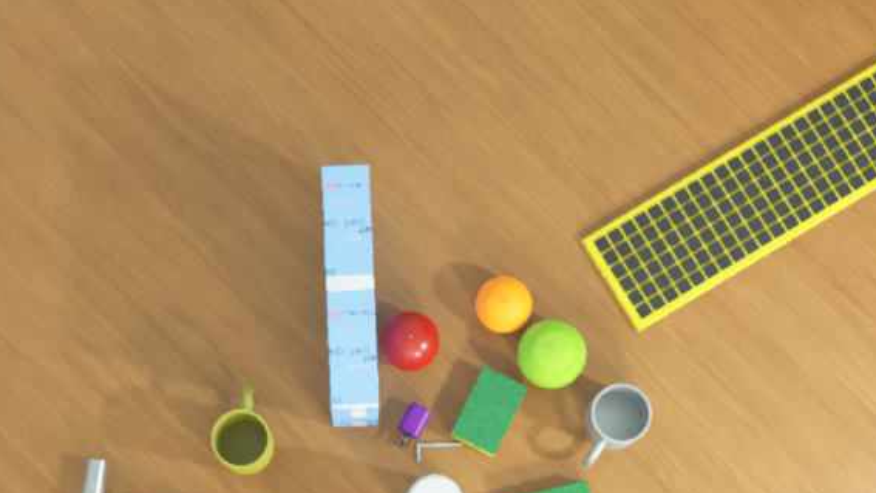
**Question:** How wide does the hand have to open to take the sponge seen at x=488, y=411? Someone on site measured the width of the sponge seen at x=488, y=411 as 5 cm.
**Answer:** 5 cm

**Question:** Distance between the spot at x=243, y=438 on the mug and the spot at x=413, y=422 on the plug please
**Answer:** ~18 cm

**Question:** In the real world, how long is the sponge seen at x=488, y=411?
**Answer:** ~8 cm

